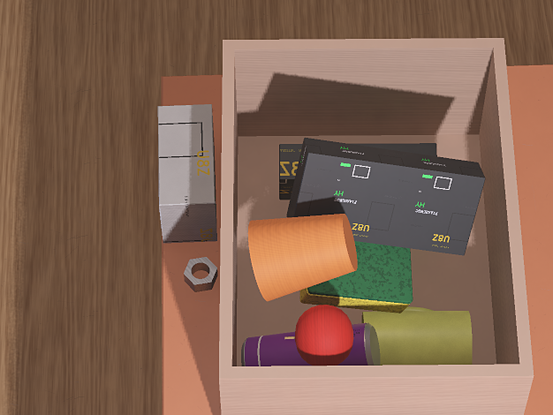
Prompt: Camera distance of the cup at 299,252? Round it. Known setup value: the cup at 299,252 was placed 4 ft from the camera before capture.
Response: 4 ft

